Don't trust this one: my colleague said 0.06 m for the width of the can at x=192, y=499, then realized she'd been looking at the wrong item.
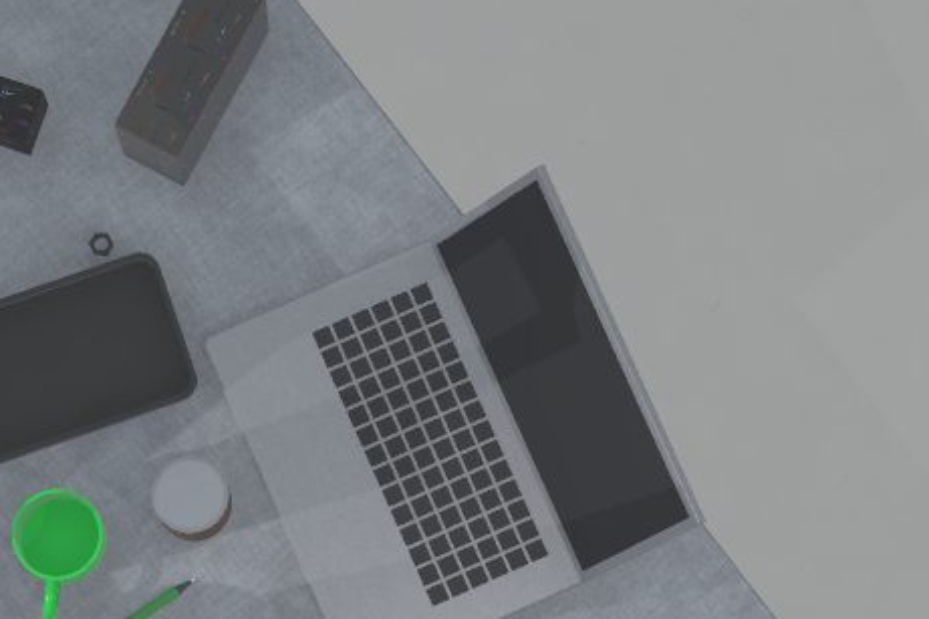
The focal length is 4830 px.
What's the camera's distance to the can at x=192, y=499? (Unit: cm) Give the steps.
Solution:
True size ≈ 6.4 cm
Edge pixels: (158, 515), (225, 482)
Size in pixels = √((225 - 158)² + (515 - 482)²) = 75 px
Depth = focal length · true size / size in pixels = 4830 · 6.4 / 75 = 412.2 cm
